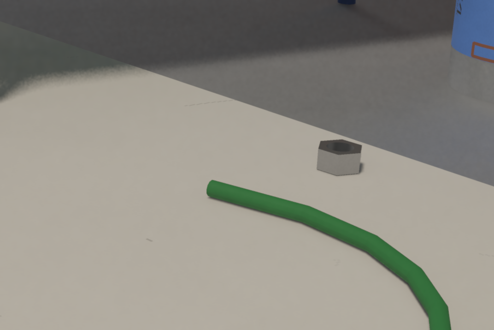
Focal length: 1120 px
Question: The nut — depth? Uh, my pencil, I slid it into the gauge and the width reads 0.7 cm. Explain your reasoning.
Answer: Actual size ≈ 1.3 cm
Edge pixels: (317, 155), (360, 159)
Size in the image = √((360 - 317)² + (159 - 155)²) = 43 px
Depth = focal length × actual size / size in the image = 1120 × 1.3 / 43 = 33.9 cm
